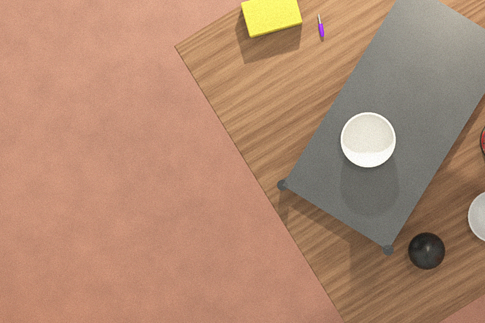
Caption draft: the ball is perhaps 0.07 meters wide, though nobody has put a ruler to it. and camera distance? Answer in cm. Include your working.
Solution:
Actual size: about 6.4 cm
Edges: (413, 264), (439, 238)
Size in pixels = sqrt((439 - 413)^2 + (264 - 238)^2) = 37 px
Focal length: about 1520 px
Depth = focal length * actual size / size in pixels = 1520 * 6.4 / 37 = 262.9 cm
